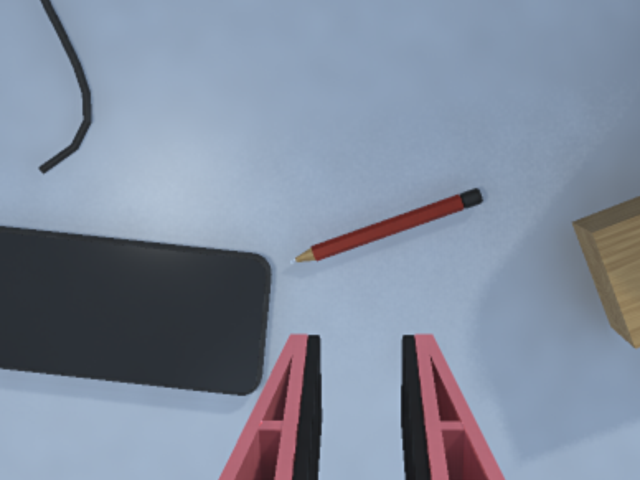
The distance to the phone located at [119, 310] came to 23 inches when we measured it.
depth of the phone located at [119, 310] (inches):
23
